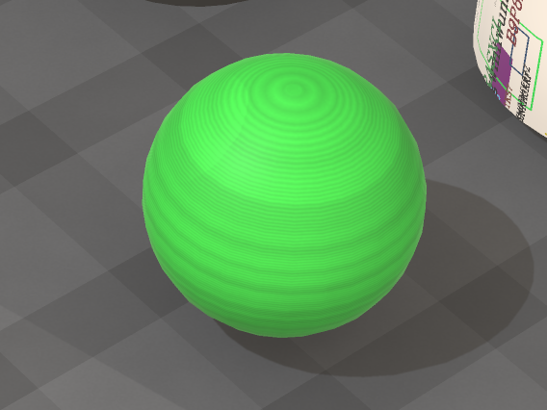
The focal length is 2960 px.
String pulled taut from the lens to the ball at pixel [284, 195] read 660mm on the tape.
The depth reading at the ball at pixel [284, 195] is 660mm.
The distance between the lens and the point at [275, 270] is 665mm.
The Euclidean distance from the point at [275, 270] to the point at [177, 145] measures 37mm.
